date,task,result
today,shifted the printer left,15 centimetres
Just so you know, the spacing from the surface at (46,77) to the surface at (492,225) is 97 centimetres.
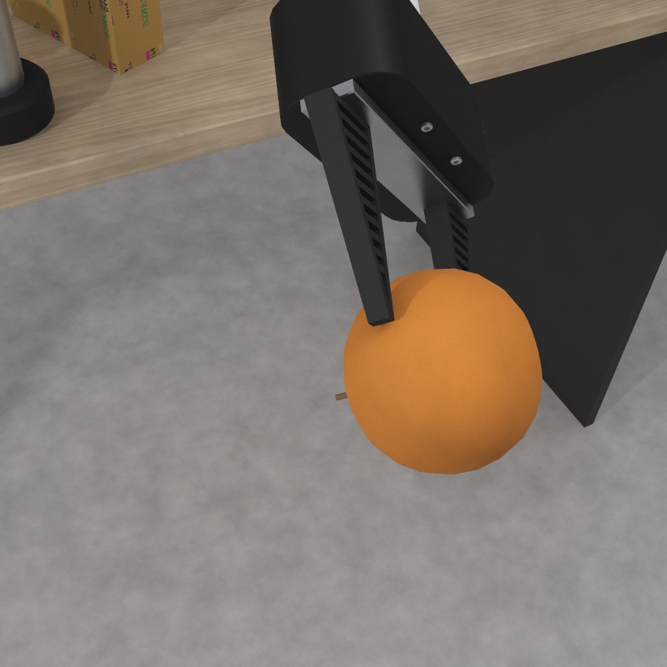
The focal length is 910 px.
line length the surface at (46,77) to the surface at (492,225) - 97 centimetres
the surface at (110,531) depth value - 134 centimetres
